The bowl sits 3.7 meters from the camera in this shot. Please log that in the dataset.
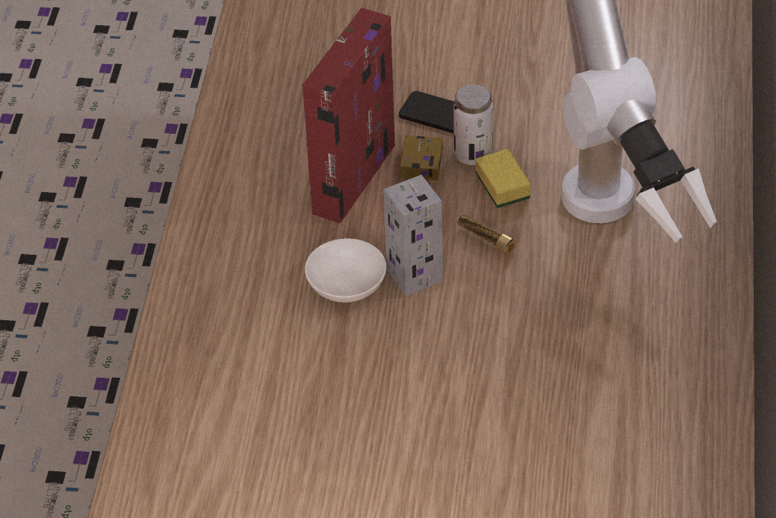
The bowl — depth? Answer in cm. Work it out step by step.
Depth ≈ 370.0 cm (given)
Answer: 370.0 cm
